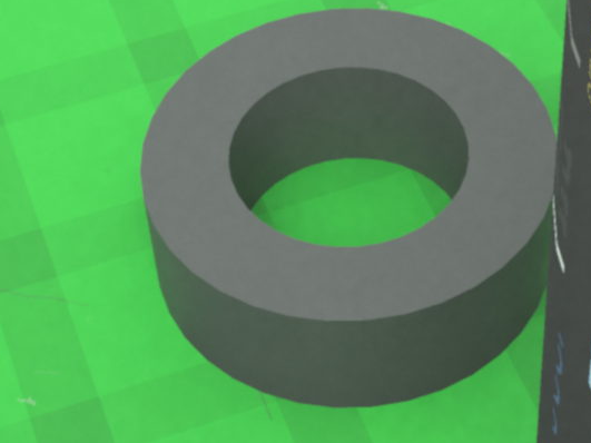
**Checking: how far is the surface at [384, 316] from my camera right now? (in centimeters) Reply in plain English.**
Close to 23.5 cm.

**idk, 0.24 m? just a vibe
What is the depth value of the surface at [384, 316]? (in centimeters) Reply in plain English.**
It's about 23.5 cm away.

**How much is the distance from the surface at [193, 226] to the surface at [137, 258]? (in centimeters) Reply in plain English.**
About 2.4 cm, straight-line.

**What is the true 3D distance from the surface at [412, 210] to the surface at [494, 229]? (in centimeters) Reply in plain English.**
~2.9 cm

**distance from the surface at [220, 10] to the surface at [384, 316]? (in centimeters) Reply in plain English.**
8.1 cm or so.

